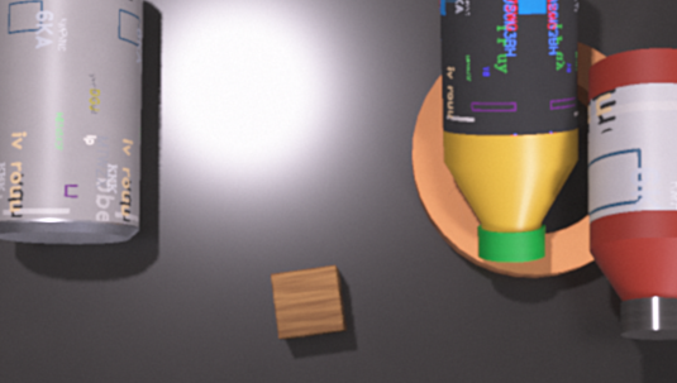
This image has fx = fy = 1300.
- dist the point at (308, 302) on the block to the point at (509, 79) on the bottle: 13.8 centimetres
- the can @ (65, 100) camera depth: 56.3 centimetres
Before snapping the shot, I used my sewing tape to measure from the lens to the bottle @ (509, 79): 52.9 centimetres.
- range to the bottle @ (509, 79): 52.9 centimetres
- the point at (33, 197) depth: 55.7 centimetres
